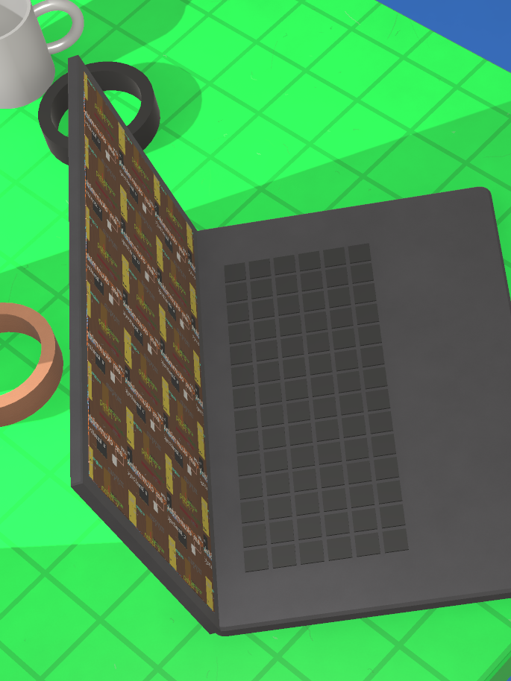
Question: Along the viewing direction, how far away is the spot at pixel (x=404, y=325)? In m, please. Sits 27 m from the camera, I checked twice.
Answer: Roughly 1.34 m. The 27 m figure must have the wrong number or unit.

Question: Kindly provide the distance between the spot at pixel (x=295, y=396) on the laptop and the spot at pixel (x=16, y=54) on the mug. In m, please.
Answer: 0.4 m

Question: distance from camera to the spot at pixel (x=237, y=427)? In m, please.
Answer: 1.31 m

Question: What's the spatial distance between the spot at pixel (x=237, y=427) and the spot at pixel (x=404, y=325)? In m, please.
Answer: 0.14 m

